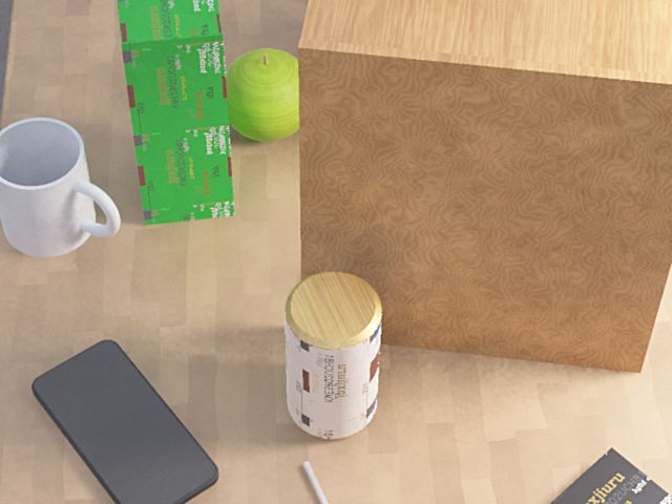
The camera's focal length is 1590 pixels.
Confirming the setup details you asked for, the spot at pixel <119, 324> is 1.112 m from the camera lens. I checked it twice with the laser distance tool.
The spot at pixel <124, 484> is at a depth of 1.024 m.
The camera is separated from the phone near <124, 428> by 1.05 m.
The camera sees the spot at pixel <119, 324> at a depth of 1.112 m.
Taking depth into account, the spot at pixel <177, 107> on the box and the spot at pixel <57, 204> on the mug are 0.113 m apart.
